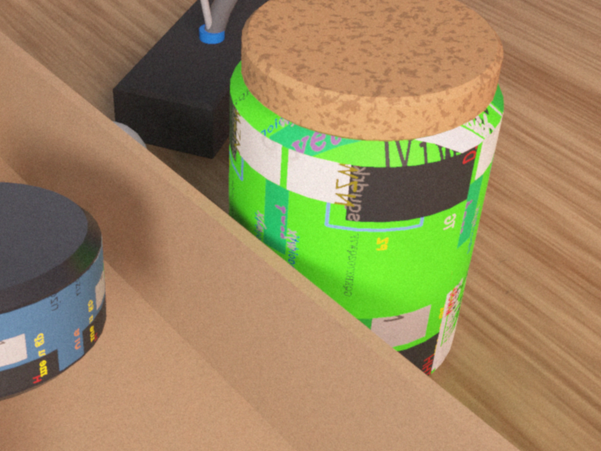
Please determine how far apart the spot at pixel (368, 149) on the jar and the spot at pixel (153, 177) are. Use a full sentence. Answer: Between the spot at pixel (368, 149) on the jar and the spot at pixel (153, 177), the distance is 87 mm.
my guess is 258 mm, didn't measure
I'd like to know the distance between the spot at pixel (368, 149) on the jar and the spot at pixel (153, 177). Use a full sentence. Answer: Measured point to point, the spot at pixel (368, 149) on the jar and the spot at pixel (153, 177) are 87 mm apart.
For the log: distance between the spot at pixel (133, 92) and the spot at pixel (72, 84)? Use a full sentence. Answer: Measured point to point, the spot at pixel (133, 92) and the spot at pixel (72, 84) are 77 mm apart.
